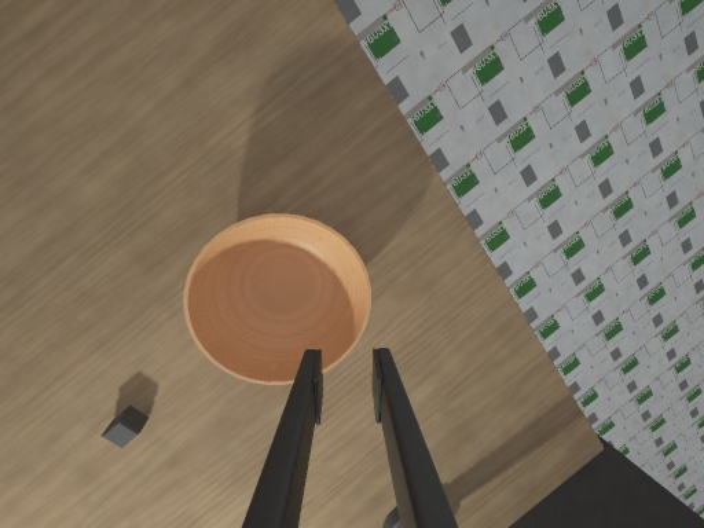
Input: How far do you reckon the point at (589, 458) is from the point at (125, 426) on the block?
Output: The distance is about 63.9 cm.
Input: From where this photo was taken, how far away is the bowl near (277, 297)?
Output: Its depth is about 30 cm.
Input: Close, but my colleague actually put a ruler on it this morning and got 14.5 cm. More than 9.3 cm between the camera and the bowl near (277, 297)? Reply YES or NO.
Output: YES
